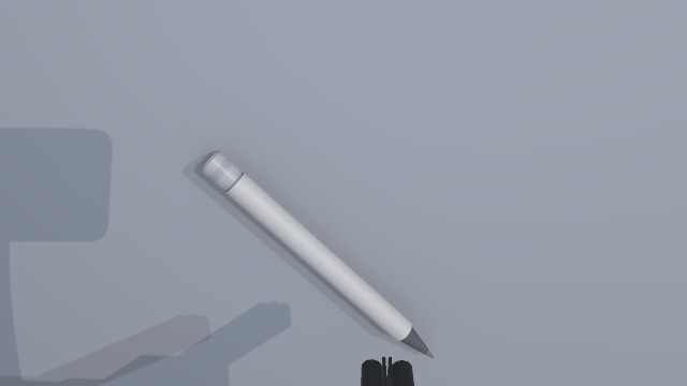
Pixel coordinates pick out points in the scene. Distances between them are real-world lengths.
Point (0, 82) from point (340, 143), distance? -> 122 mm
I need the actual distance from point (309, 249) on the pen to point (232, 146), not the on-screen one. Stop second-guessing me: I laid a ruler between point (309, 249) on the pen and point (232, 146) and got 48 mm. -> 48 mm
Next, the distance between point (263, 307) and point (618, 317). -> 151 mm
